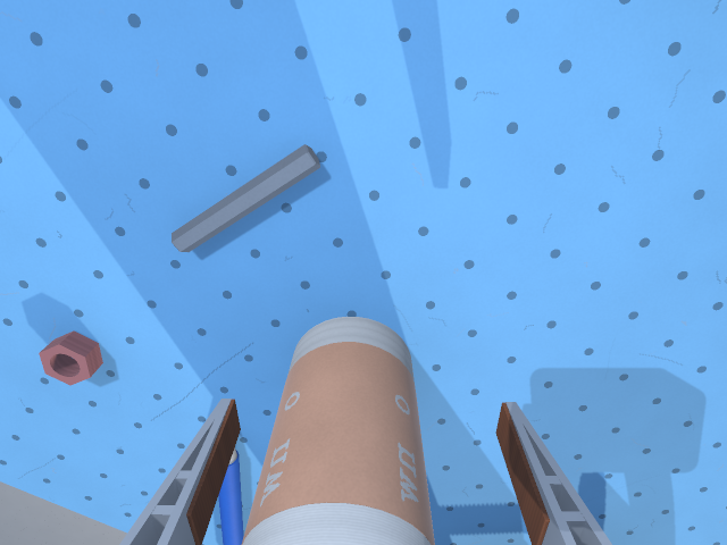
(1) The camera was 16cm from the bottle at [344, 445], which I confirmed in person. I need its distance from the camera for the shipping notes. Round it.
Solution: 16cm
